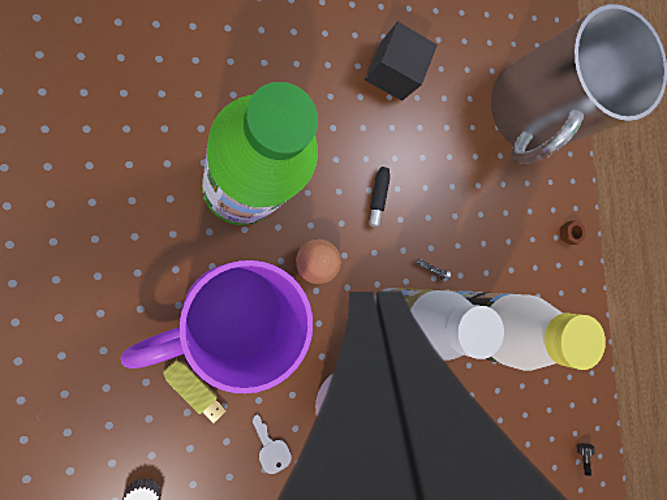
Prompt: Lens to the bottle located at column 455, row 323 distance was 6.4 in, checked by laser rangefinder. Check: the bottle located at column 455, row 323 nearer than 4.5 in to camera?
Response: No.

